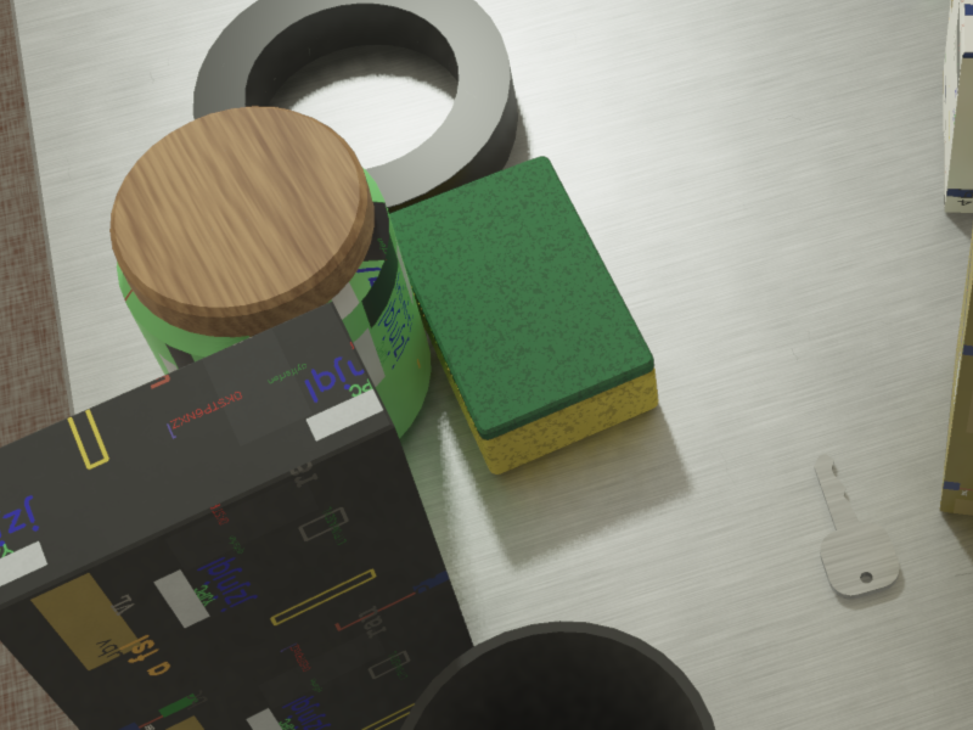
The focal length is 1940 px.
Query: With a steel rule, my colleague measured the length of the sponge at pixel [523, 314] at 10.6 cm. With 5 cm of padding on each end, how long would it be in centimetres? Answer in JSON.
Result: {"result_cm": 20.6}
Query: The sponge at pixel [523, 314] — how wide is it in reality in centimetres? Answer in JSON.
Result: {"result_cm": 6.8}
